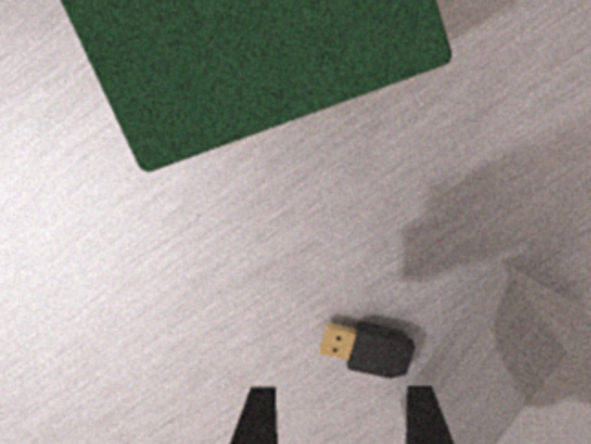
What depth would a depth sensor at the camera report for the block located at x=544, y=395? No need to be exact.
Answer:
17 cm
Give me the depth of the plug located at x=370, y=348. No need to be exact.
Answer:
23 cm
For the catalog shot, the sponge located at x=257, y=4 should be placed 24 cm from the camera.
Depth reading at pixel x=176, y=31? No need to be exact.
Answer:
16 cm
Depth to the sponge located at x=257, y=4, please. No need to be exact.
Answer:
16 cm
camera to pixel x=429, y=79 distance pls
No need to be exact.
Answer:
20 cm
